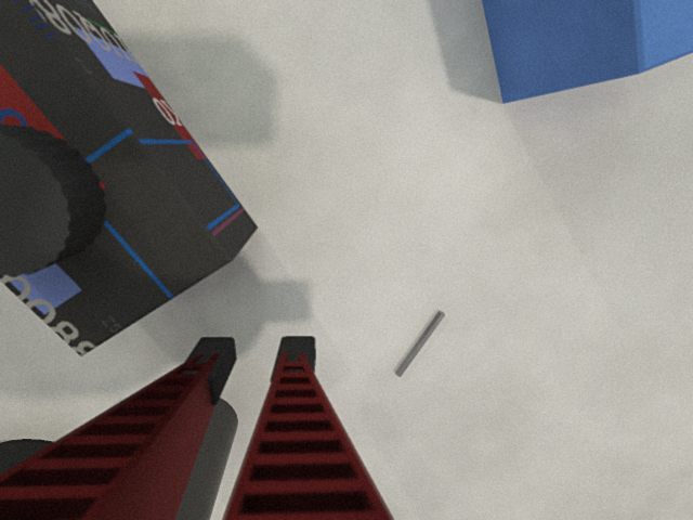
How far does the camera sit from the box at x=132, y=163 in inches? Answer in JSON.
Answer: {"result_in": 3}
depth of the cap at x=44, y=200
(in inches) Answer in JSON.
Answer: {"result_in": 2.6}
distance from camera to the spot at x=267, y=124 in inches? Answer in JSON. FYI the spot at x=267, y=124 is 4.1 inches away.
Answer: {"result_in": 4.1}
